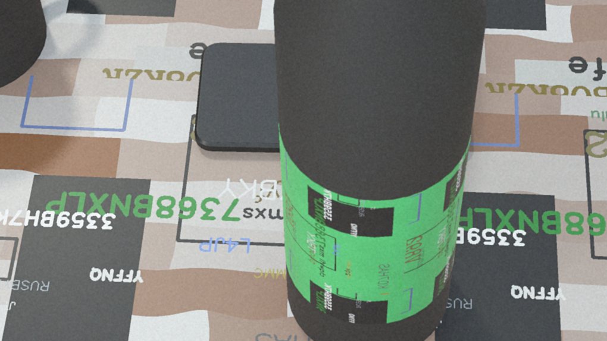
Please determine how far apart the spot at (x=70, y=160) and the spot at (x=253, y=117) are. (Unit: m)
They're about 0.109 metres apart.
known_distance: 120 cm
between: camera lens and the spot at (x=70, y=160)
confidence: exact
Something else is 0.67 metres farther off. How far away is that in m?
Going by the figure you gave, it's 1.87 metres.
